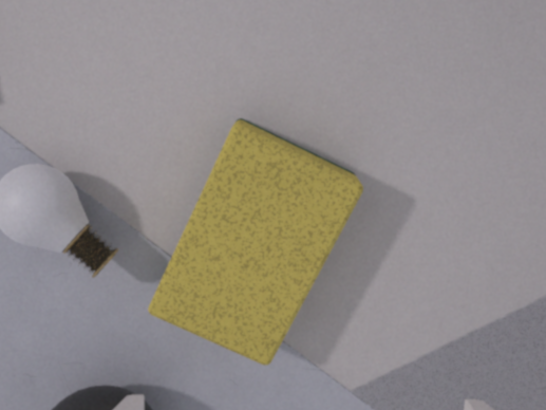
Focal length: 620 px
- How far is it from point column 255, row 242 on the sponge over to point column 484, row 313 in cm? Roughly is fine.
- Looks like 12cm.
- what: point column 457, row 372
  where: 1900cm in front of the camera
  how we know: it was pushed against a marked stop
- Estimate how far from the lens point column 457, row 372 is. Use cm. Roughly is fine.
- Roughly 99cm. The 1900cm figure must have the wrong number or unit.
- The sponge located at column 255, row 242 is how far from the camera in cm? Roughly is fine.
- Close to 25cm.
